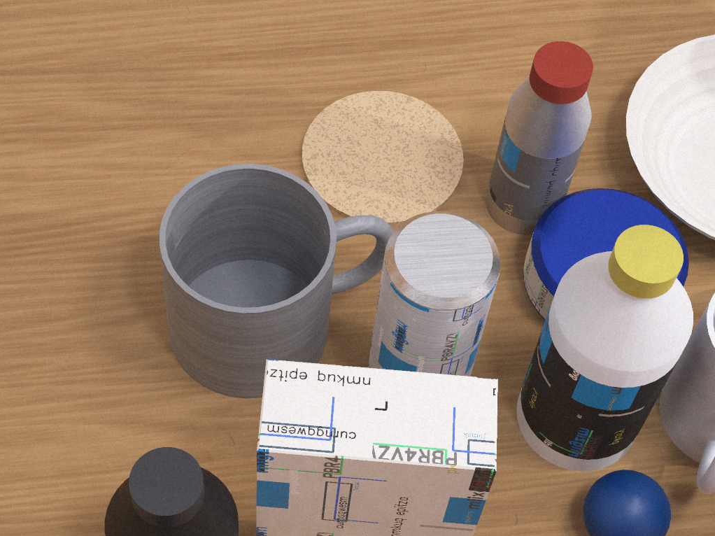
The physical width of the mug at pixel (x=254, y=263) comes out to 3.9 inches.
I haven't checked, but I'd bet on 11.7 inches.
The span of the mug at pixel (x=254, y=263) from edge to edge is 3.9 inches.
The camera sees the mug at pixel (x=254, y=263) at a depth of 31.9 inches.
